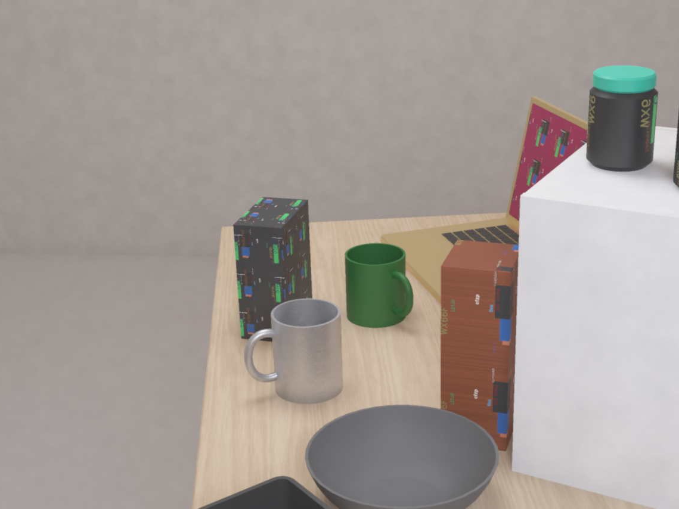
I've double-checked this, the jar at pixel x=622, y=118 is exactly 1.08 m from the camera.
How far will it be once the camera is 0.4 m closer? 0.68 m
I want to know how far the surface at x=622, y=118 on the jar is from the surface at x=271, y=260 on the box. 0.51 m
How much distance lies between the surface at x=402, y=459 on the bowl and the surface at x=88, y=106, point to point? 2.87 m
